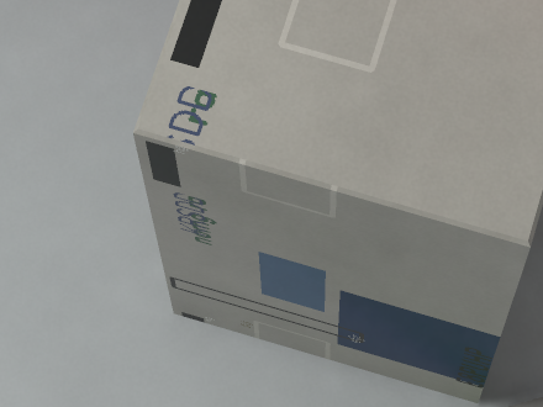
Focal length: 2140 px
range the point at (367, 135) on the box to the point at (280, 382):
13.4 cm
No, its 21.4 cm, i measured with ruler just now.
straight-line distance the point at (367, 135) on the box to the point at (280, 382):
21.4 cm
